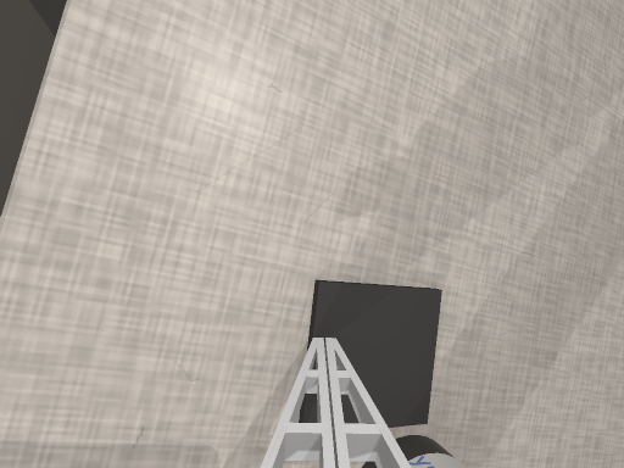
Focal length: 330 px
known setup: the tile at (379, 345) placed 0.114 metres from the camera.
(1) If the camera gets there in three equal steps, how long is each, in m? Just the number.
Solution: 0.038
